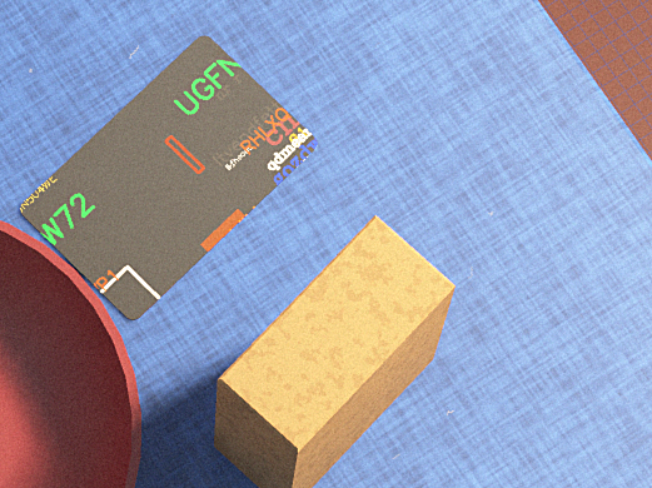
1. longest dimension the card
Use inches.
approx. 3.4 inches
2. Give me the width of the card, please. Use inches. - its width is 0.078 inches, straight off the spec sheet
That 0.078 inches doesn't fit this picture. I'd estimate 2.1 inches.
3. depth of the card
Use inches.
approx. 45.8 inches
